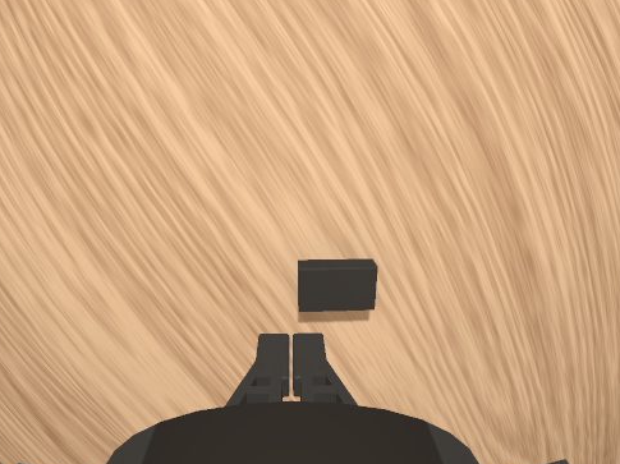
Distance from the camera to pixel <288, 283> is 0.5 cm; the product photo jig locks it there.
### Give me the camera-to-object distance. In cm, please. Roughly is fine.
I think there's been a mix-up: it looks like 29 cm, not 0.5 cm.

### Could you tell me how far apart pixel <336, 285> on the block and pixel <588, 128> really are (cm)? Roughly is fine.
The distance is about 26 cm.

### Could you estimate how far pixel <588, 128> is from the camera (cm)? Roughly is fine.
Roughly 28 cm from the viewpoint.

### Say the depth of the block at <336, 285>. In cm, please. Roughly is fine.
Close to 27 cm.

